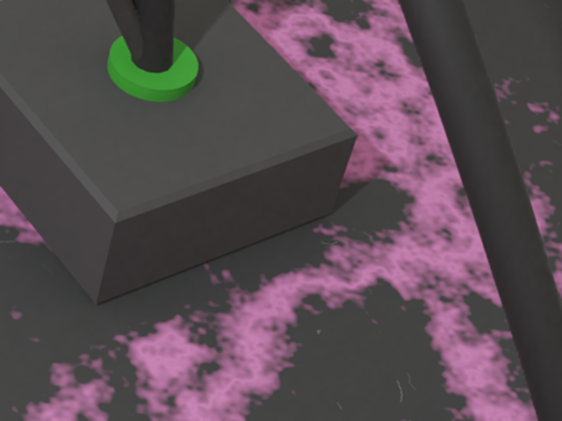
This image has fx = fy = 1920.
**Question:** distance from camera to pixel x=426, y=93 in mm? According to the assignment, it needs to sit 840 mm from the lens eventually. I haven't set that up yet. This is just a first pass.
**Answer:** 705 millimeters

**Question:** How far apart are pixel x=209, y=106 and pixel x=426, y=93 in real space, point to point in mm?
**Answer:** 122 millimeters

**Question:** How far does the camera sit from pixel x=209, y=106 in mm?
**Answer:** 610 millimeters

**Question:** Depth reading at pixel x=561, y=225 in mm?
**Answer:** 669 millimeters

